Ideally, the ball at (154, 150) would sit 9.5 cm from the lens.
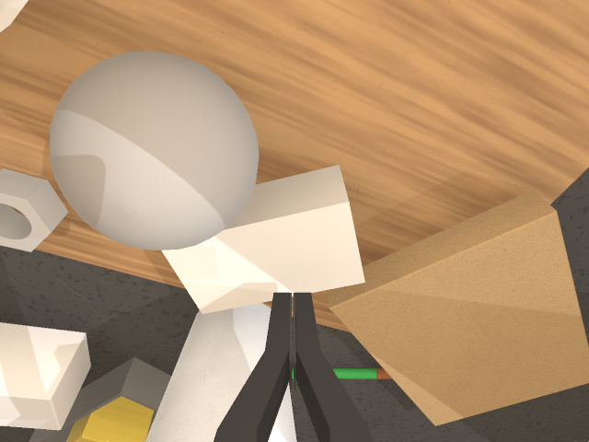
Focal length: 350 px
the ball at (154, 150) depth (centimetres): 9.3
